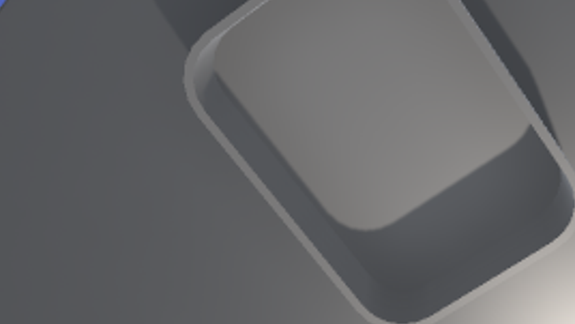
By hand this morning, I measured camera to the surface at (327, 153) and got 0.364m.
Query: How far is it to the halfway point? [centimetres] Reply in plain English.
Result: Going by the figure you gave, it's 18.2 centimetres.
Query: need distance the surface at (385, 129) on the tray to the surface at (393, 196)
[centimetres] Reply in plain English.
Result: In the real scene, the surface at (385, 129) on the tray and the surface at (393, 196) are separated by 3.6 centimetres, point to point.
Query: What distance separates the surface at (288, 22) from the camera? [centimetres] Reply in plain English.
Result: The z-distance from the camera to the surface at (288, 22) is 34.5 centimetres.
